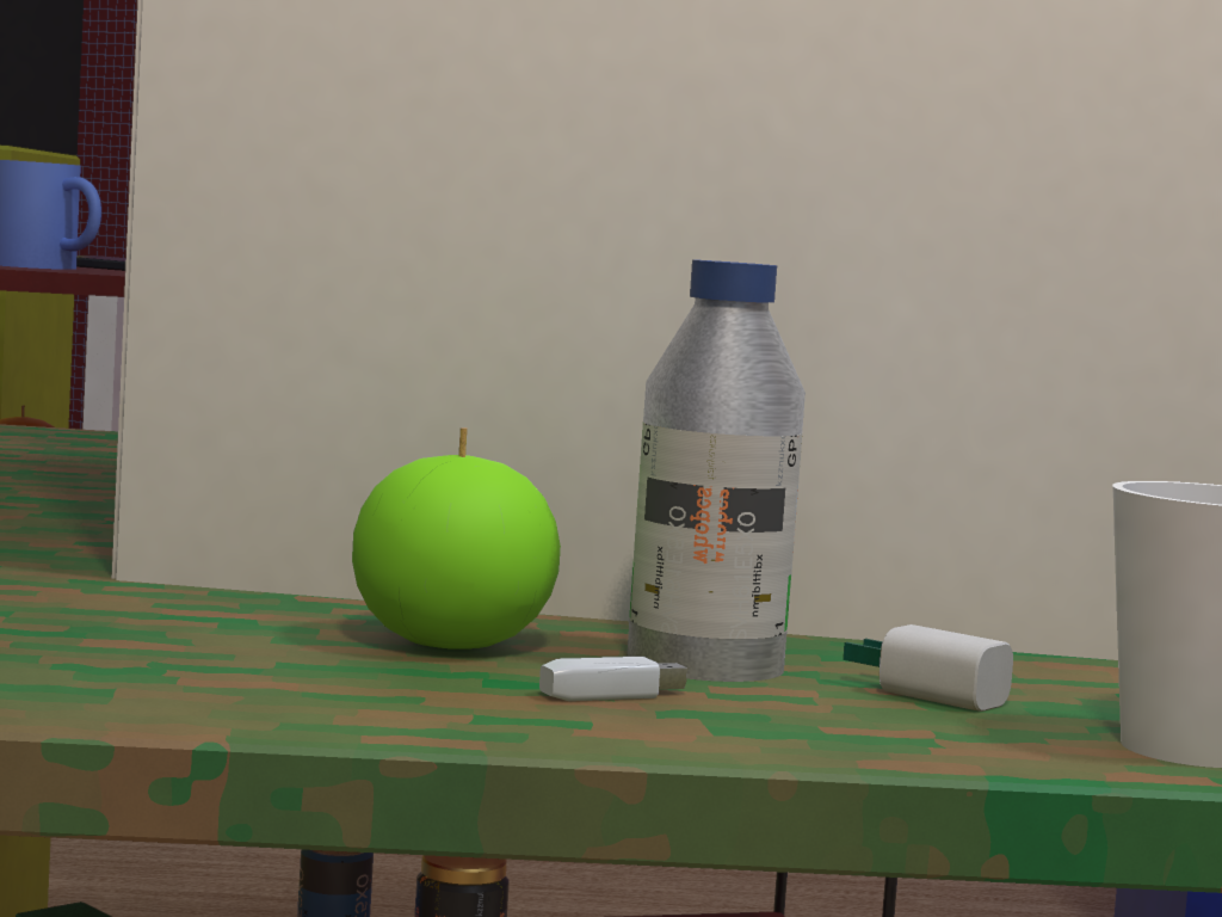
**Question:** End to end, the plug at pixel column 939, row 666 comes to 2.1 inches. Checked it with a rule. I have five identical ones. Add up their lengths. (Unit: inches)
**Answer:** 10.5

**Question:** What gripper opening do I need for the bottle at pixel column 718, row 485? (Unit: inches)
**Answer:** 2

